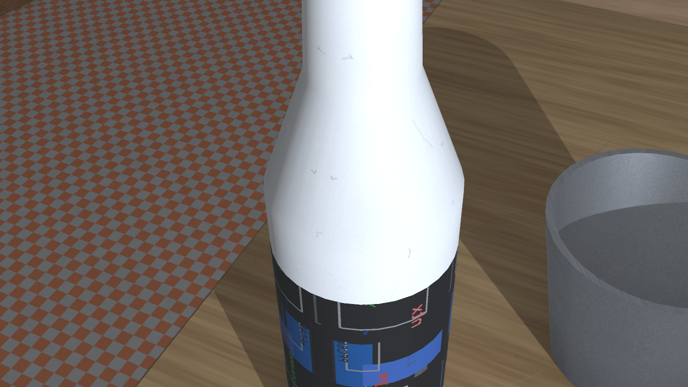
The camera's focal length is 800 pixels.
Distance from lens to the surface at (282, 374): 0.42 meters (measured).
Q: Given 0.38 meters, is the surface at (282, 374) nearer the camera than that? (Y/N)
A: N.
